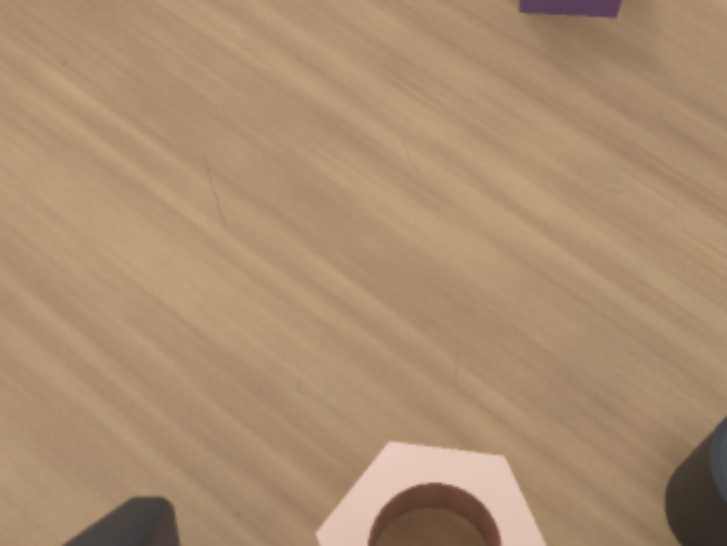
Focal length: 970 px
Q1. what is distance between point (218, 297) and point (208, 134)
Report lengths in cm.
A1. I get 4.5 centimeters.

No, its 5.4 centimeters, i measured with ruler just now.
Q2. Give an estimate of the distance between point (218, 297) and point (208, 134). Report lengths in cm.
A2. Straight line: 5.4 centimeters.

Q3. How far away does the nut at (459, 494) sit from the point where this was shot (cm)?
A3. That's 22.3 centimeters.

